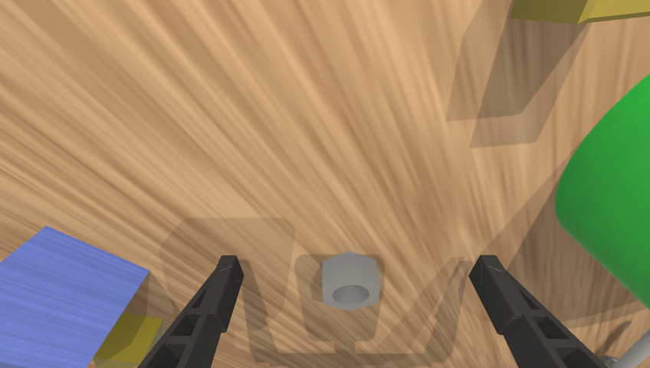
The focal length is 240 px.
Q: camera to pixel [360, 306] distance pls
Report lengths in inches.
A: 4.6 inches.
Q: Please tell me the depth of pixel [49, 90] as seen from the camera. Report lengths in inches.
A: 2.8 inches.
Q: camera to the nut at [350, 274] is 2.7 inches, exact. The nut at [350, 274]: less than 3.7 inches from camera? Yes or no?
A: Yes.
